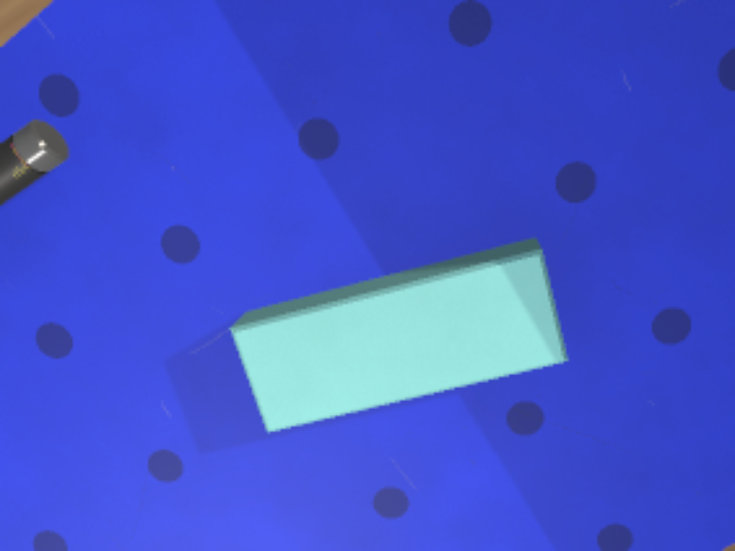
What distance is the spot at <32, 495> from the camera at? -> 27 cm
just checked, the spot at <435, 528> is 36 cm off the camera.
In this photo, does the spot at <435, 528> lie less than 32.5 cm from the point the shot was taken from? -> no
